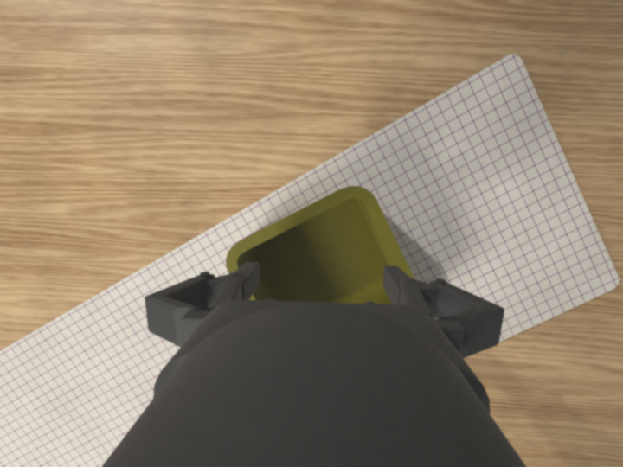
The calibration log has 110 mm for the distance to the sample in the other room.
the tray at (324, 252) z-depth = 231 mm
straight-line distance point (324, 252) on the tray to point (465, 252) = 116 mm
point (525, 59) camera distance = 207 mm
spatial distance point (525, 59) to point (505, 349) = 232 mm
